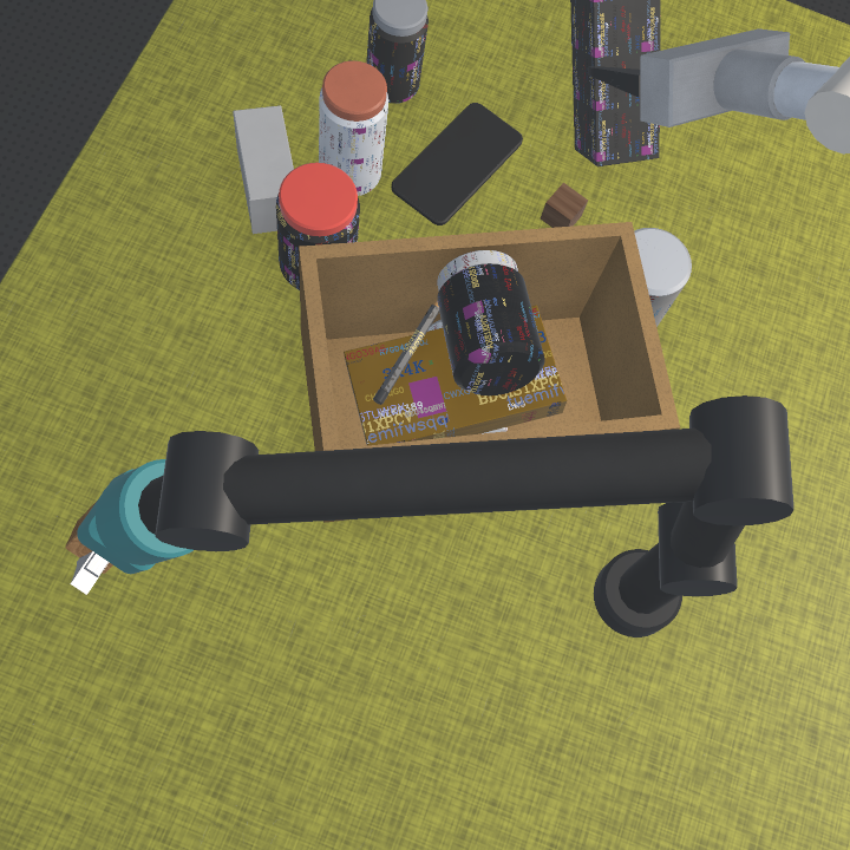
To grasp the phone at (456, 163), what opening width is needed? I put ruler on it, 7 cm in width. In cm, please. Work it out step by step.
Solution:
Physical span ≈ 7.0 cm (from the question)
There's nothing to calculate: the width is 7.0 cm.
